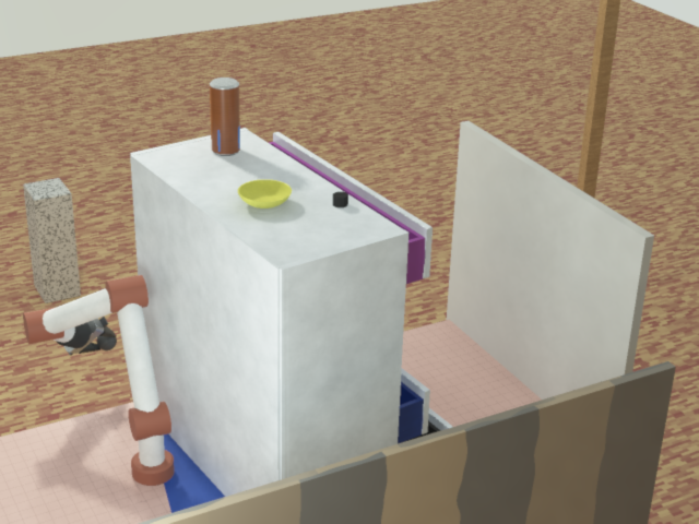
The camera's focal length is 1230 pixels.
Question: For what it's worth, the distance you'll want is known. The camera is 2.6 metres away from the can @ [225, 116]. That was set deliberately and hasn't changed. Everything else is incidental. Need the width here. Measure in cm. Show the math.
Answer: Distance ≈ 260.0 cm (as stated)
Opposite edges: (211, 116), (239, 116)
Size in pixels = 239 − 211 = 28 px
True size = distance × size in pixels ÷ focal length = 260.0 × 28 ÷ 1230 = 5.9 cm
